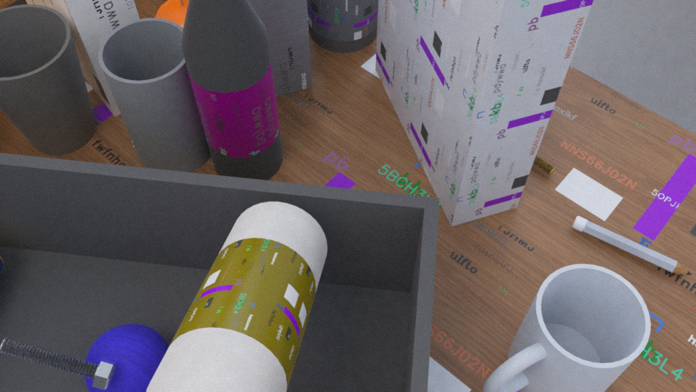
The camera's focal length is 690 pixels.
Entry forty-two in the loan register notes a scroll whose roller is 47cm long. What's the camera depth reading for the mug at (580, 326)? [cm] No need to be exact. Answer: 49cm
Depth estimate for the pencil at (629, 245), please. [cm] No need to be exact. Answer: 54cm
